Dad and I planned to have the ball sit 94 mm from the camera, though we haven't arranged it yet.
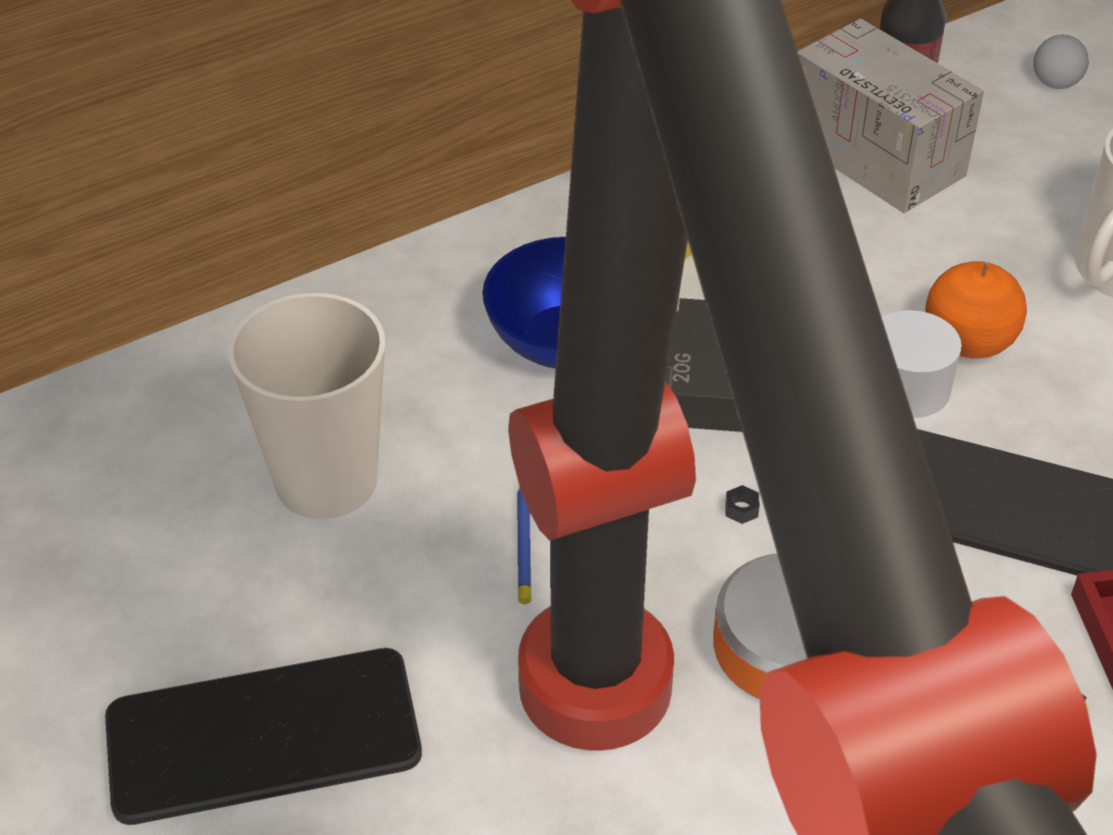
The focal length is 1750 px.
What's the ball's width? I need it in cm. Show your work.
Depth ~ 130.8 cm
Edges: (1033, 61), (1088, 61)
Size in the image = 1088 - 1033 = 55 px
True size = depth * size in the image / focal length = 130.8 * 55 / 1750 = 4.1 cm
